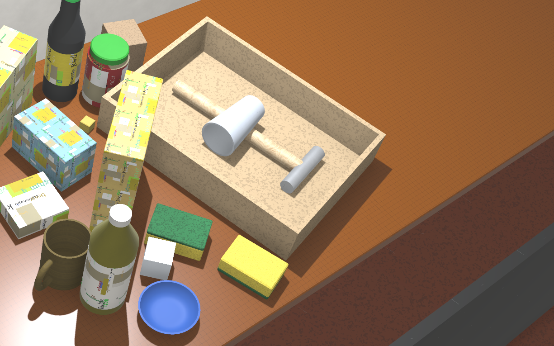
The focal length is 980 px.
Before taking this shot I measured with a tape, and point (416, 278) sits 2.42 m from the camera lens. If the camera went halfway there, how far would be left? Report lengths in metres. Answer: 1.21 m.
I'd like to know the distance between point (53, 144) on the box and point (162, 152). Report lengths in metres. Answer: 0.18 m.
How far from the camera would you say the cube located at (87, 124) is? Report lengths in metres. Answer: 1.64 m.
